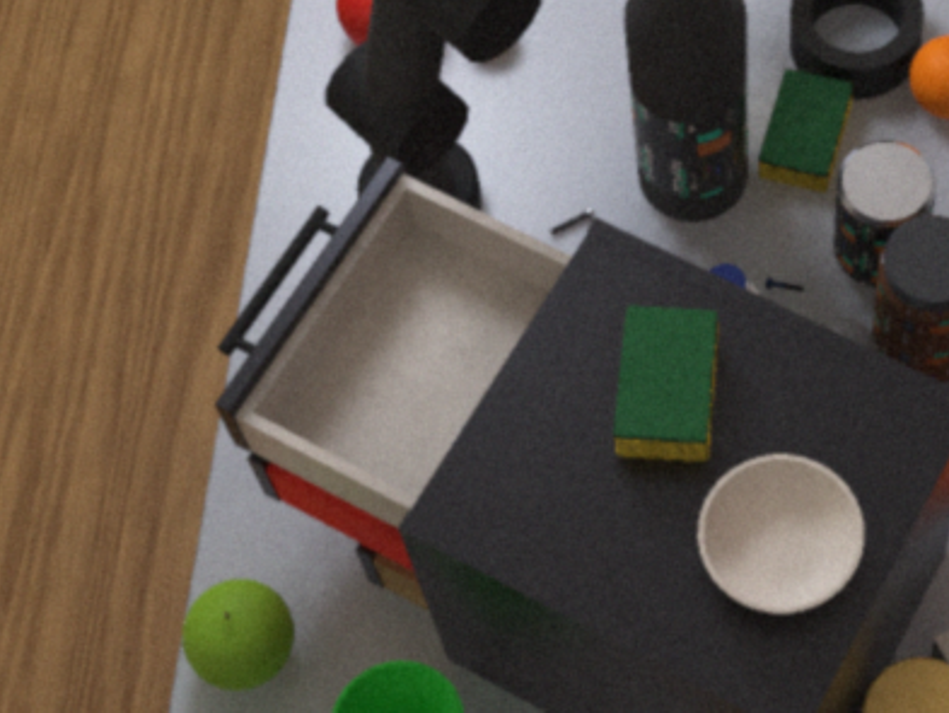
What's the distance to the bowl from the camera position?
approx. 4.7 feet
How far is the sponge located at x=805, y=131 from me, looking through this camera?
approx. 6.1 feet
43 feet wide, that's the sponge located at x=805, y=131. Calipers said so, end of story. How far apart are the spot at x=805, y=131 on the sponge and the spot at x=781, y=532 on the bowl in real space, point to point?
approx. 1.6 feet
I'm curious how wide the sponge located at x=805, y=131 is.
It looks closer to 0.2 feet, so I'd double-check that 43 feet.
